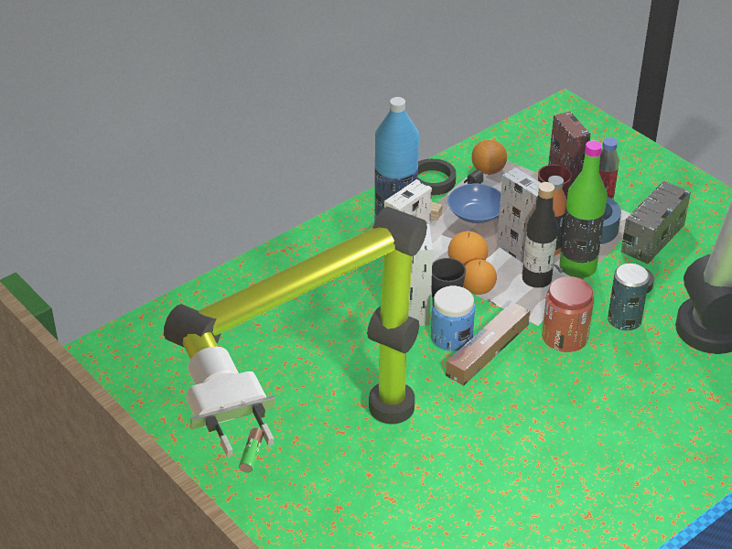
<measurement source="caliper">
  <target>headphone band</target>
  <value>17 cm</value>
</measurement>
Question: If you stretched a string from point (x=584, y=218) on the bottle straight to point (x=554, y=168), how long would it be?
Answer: about 25 cm

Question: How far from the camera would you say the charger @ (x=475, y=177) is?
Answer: about 309 cm

